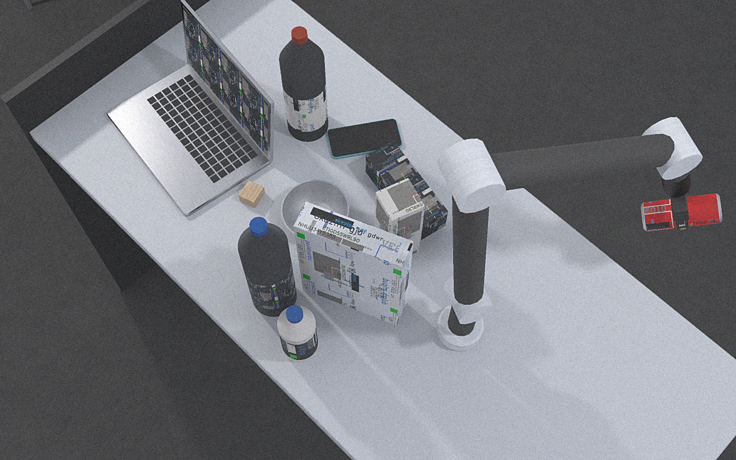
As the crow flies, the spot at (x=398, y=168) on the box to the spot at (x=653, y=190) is 136 centimeters.
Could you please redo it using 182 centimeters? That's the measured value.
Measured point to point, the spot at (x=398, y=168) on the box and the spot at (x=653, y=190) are 182 centimeters apart.
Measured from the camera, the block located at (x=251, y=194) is 249 centimeters away.
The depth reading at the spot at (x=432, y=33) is 425 centimeters.
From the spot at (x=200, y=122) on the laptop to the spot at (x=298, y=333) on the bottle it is 78 centimeters.
